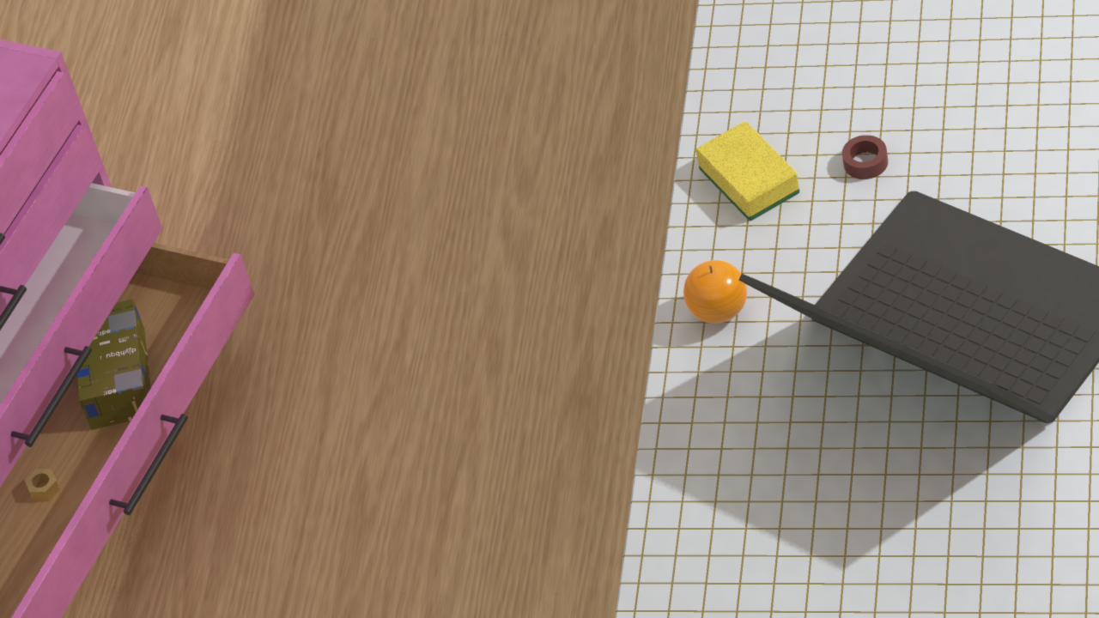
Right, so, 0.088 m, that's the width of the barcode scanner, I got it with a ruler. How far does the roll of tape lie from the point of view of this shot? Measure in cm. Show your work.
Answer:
True size ≈ 4.8 cm
Edges: (843, 160), (887, 154)
Size in the image = √((887 - 843)² + (160 - 154)²) = 44 px
Focal length ≈ 3530 px
Distance from the camera = focal length × true size / size in the image = 3530 × 4.8 / 44 = 385.1 cm
